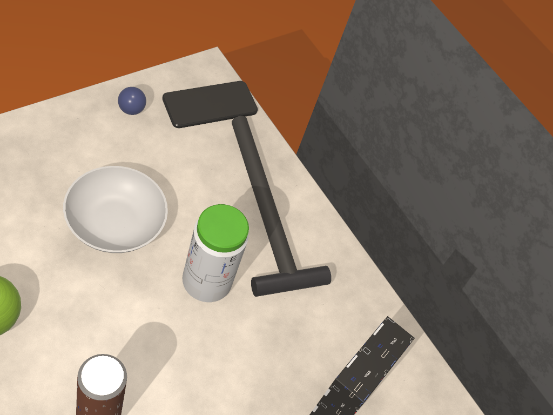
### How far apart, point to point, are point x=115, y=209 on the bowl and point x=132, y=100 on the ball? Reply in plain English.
In the real scene, point x=115, y=209 on the bowl and point x=132, y=100 on the ball are separated by 18 cm, point to point.

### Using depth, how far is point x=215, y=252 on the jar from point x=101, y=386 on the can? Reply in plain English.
The straight-line distance between point x=215, y=252 on the jar and point x=101, y=386 on the can is 22 cm.

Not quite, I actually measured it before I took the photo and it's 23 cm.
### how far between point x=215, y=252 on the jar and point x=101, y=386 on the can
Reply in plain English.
Going straight from point x=215, y=252 on the jar to point x=101, y=386 on the can covers 23 cm.

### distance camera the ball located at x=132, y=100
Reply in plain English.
Along the camera's viewing axis, the ball located at x=132, y=100 is 131 cm out.

